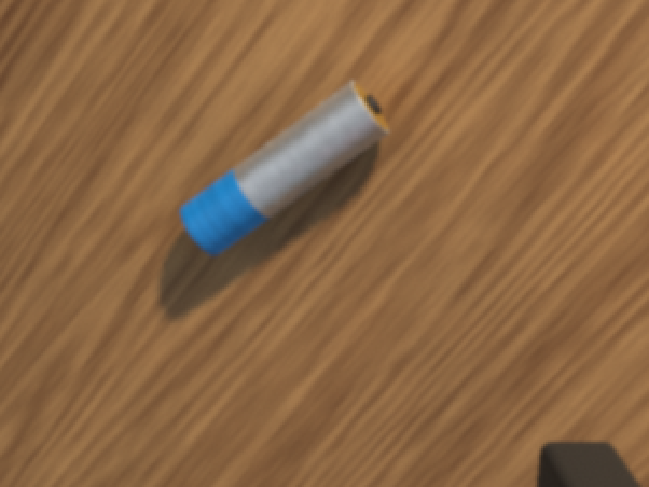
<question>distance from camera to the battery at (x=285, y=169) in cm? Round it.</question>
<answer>24</answer>
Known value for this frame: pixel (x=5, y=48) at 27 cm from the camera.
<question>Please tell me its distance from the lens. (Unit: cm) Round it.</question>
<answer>27</answer>
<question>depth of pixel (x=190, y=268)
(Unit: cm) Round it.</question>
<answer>26</answer>
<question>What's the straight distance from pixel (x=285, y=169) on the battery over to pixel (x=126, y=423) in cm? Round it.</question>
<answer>8</answer>
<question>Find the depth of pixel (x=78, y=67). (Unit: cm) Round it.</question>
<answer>27</answer>
